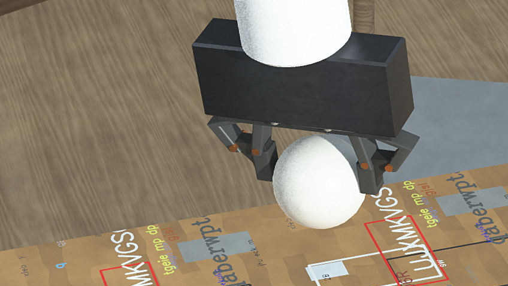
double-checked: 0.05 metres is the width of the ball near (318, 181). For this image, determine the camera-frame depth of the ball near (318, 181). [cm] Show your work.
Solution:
Actual span = 5.0 cm (given)
Edges: (274, 191), (357, 173)
Span in the image = √((357 − 274)² + (191 − 173)²) = 85 px
Focal length ≈ 2290 px
Distance = focal length × actual span ÷ span in the image = 2290 × 5.0 ÷ 85 = 134.7 cm
